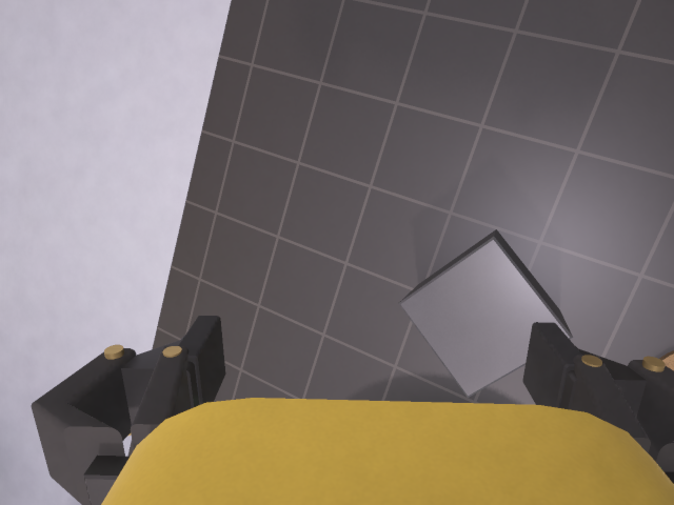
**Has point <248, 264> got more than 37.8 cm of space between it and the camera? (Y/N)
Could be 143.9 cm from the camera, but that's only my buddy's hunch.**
N

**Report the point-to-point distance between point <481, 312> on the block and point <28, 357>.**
158.1 cm

